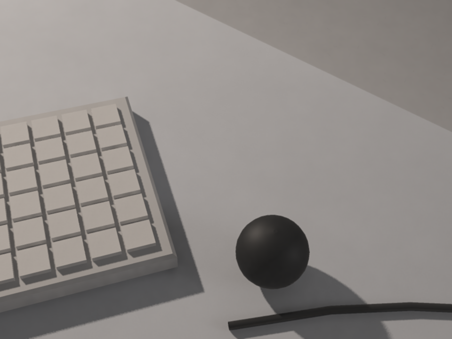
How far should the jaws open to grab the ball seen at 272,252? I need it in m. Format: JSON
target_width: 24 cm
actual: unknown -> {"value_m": 0.039}
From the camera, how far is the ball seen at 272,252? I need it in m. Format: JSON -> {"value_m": 0.325}
